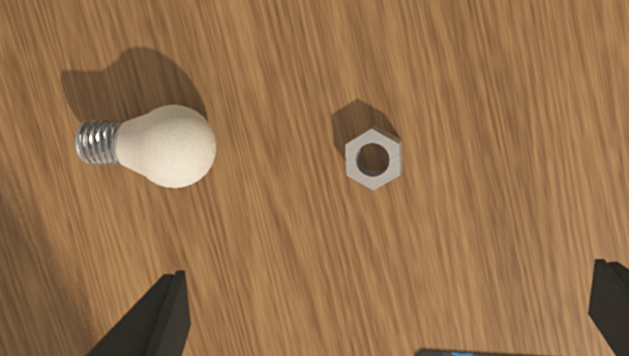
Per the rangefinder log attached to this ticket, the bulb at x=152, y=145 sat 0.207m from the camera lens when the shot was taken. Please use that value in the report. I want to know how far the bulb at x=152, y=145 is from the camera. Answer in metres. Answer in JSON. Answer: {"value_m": 0.207}
